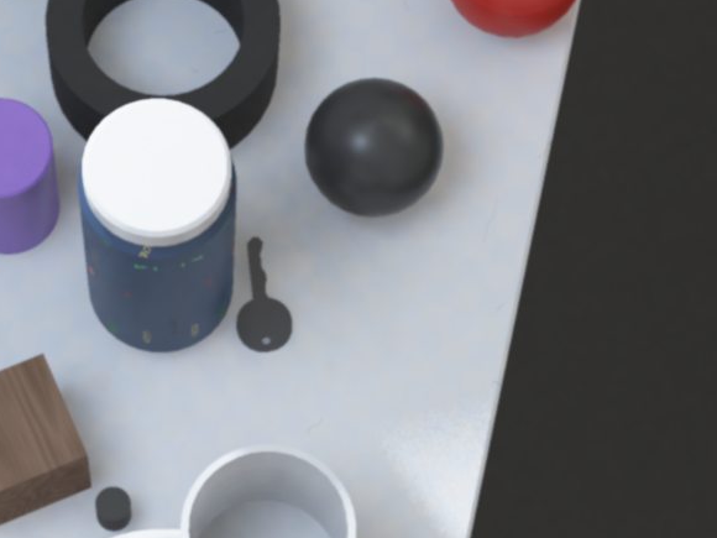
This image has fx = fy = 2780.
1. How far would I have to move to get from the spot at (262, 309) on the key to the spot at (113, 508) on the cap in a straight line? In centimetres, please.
12.3 cm
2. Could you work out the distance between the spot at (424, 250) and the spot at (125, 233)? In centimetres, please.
20.4 cm
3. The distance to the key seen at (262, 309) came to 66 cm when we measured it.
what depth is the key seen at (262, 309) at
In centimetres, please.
66 cm
